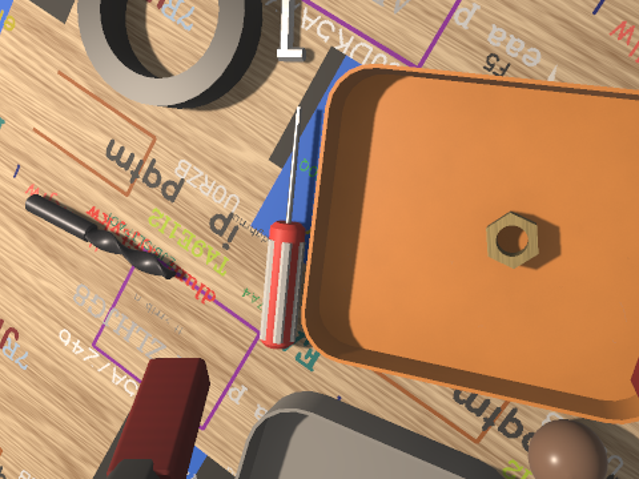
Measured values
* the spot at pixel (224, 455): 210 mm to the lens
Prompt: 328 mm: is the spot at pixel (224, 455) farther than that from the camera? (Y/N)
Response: N

